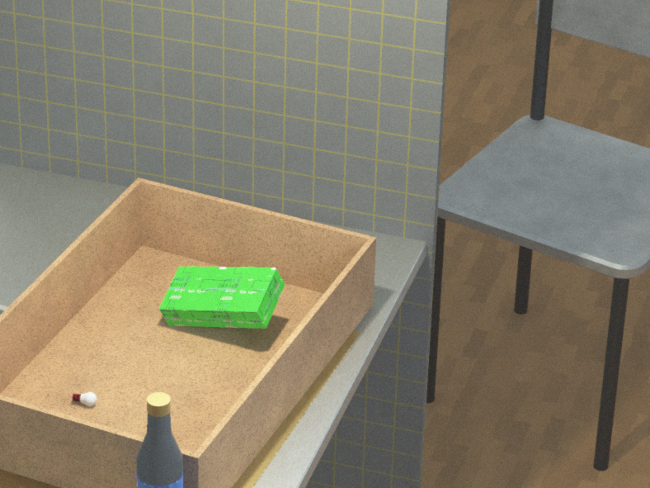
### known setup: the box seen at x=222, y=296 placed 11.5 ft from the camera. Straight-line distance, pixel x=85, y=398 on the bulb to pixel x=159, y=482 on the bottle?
1.2 ft.

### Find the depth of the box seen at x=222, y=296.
11.5 ft.

